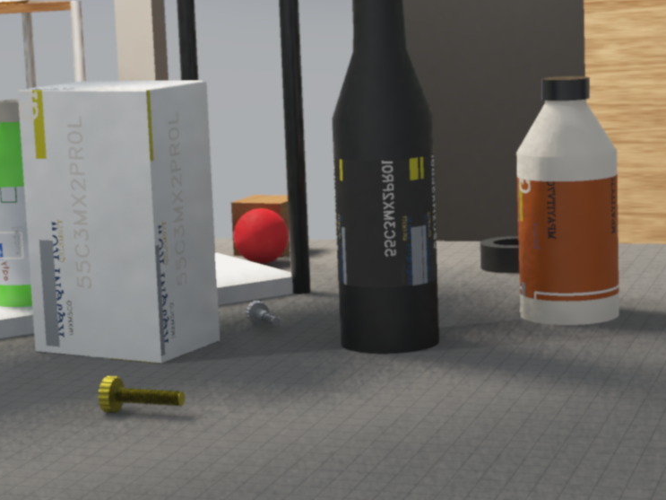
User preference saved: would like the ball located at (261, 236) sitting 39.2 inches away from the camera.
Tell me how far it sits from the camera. 52.6 inches
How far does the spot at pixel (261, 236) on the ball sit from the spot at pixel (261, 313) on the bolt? 8.6 inches
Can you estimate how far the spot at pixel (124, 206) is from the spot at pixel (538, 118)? 10.6 inches
